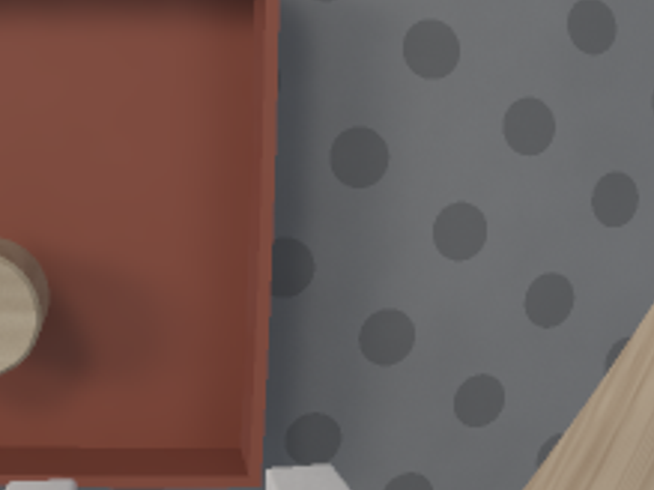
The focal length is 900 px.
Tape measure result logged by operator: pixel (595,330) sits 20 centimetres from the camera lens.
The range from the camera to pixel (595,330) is 20 centimetres.
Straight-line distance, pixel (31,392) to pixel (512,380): 10 centimetres.
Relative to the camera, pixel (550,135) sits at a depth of 19 centimetres.
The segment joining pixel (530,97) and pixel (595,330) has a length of 5 centimetres.
